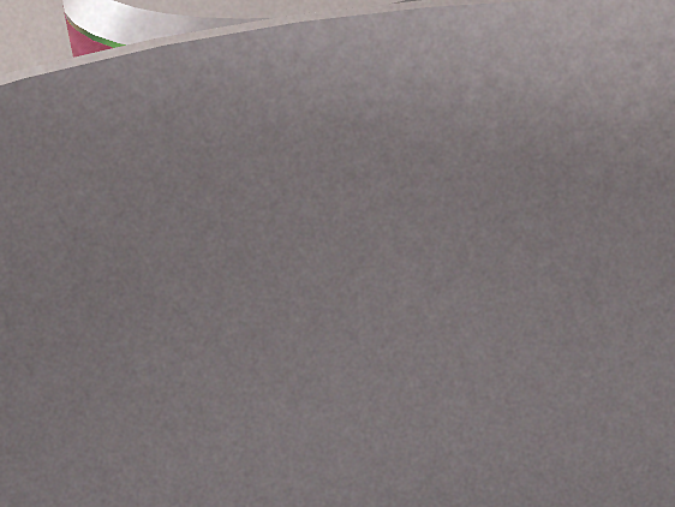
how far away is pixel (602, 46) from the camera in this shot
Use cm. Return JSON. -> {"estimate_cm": 15.3}
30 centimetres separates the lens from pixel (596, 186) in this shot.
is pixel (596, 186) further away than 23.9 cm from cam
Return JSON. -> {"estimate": true}
